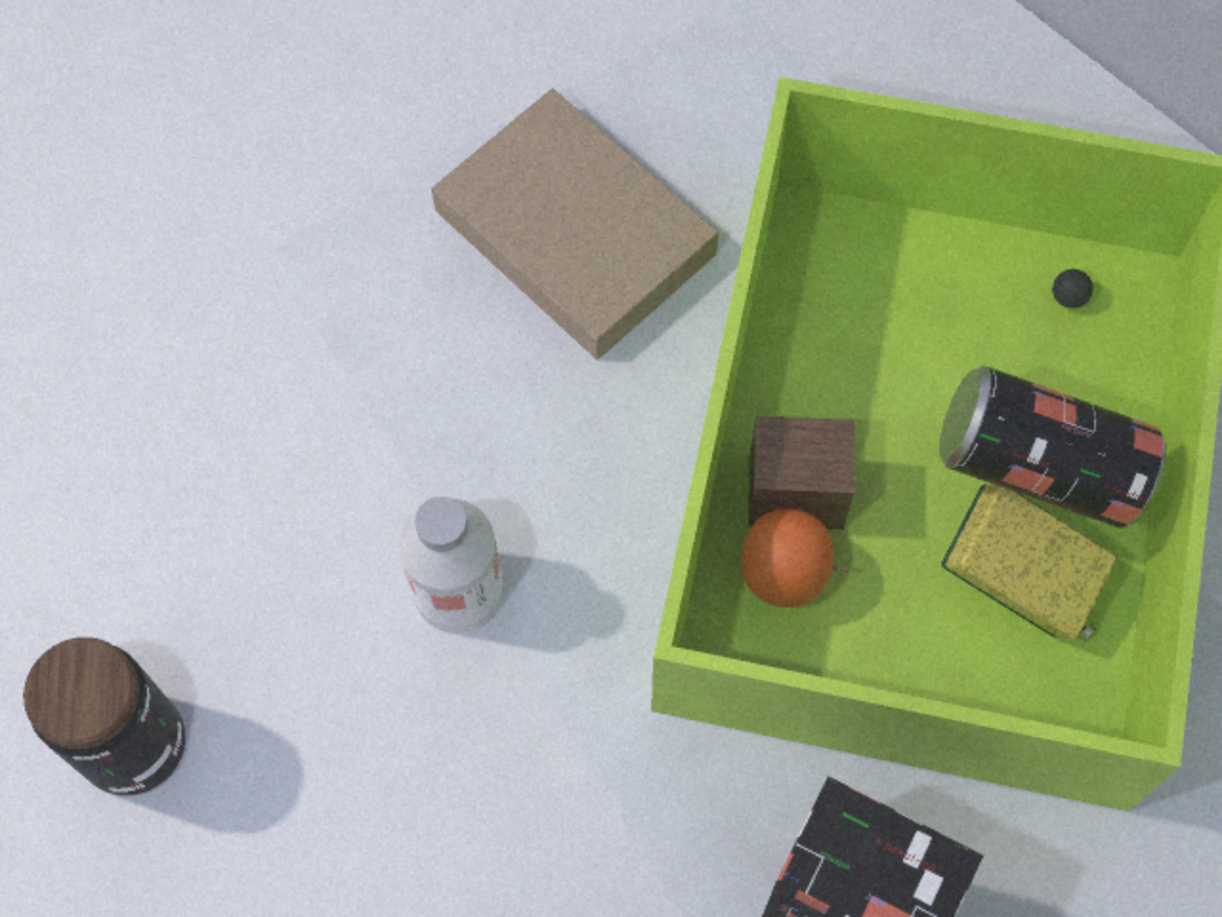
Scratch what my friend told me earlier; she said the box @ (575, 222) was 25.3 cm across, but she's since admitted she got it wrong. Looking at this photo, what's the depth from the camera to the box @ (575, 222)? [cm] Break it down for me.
Physical size: about 16.7 cm
Edge pixels: (489, 140), (663, 301)
Size in pixels = sqrt((663 - 489)^2 + (301 - 140)^2) = 237 px
Focal length: about 1890 px
Depth = focal length * physical size / size in pixels = 1890 * 16.7 / 237 = 133.2 cm
